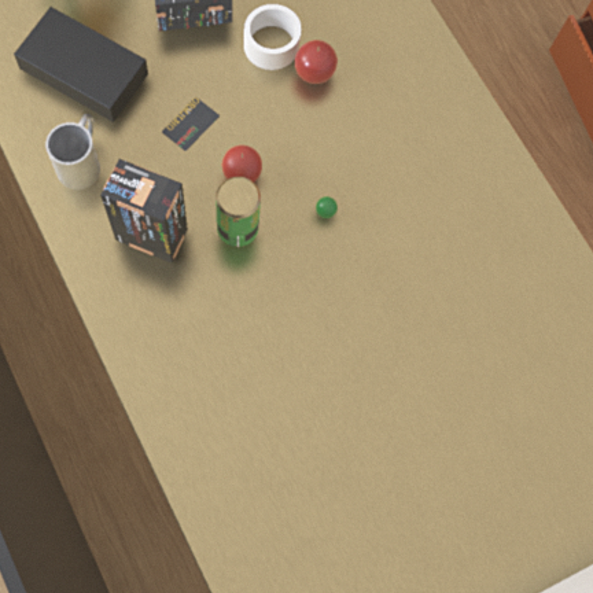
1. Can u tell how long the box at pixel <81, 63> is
0.2 m.
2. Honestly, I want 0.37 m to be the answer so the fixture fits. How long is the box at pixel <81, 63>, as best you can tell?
0.2 m.
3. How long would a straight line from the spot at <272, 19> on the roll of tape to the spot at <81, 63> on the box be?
0.33 m.
